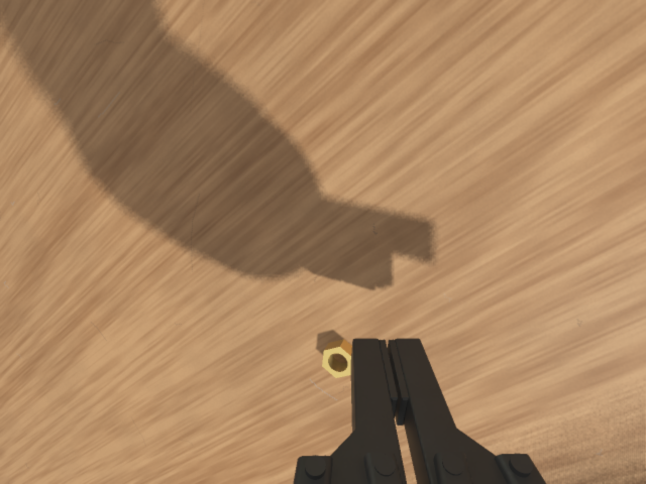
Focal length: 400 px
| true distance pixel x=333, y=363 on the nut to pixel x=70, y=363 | 160 mm |
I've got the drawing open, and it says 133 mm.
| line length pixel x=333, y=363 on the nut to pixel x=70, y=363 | 133 mm |
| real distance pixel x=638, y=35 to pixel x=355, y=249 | 88 mm |
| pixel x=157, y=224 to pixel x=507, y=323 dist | 126 mm |
